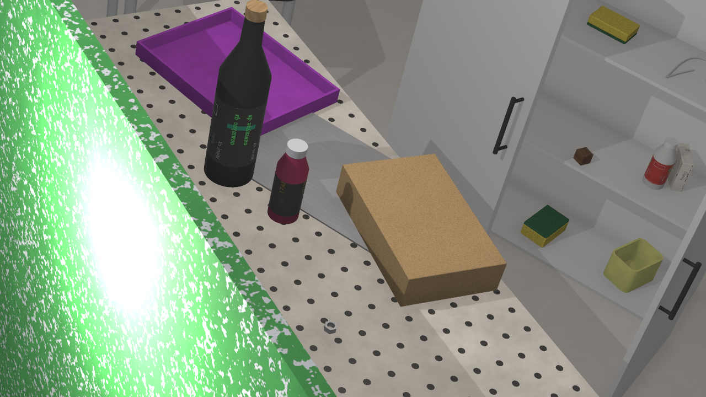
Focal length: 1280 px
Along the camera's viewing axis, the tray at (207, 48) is 2.19 m out.
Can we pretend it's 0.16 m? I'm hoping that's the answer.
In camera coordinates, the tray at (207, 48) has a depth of 2.19 m.
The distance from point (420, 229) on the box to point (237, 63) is 0.35 m.
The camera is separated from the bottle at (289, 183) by 1.85 m.
